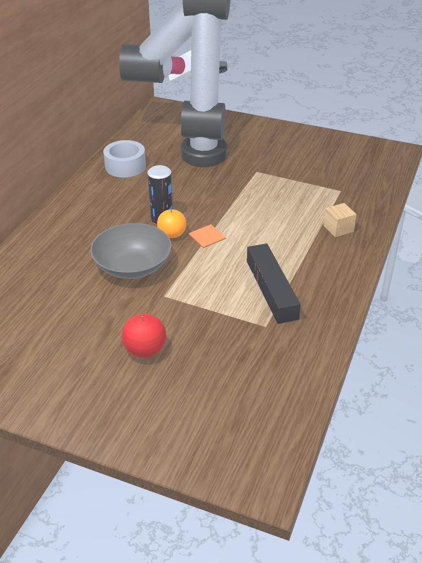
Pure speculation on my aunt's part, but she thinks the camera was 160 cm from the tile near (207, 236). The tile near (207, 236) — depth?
around 162 cm
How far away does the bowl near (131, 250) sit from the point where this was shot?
around 158 cm
